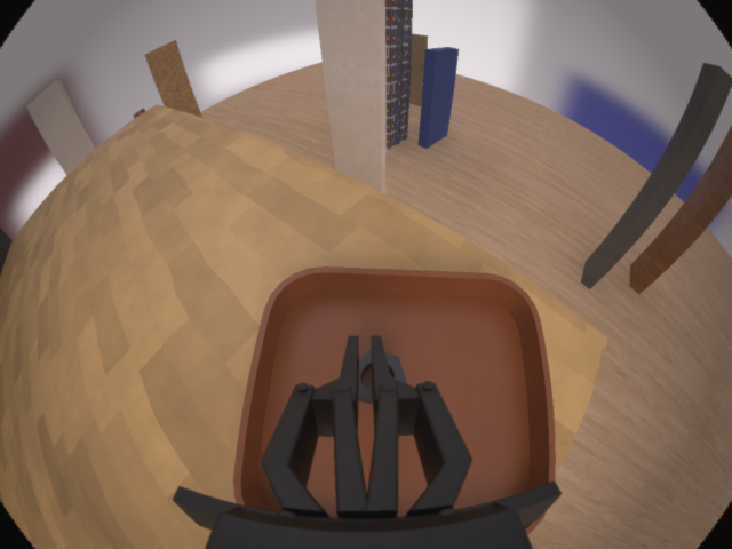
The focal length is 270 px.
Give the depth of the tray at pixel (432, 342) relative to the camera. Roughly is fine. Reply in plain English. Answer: Somewhere near 22 centimeters.
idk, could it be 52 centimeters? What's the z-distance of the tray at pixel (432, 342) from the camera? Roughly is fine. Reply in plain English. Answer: I'd estimate 22 centimeters.
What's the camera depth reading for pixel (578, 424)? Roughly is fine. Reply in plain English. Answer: Around 16 centimeters.
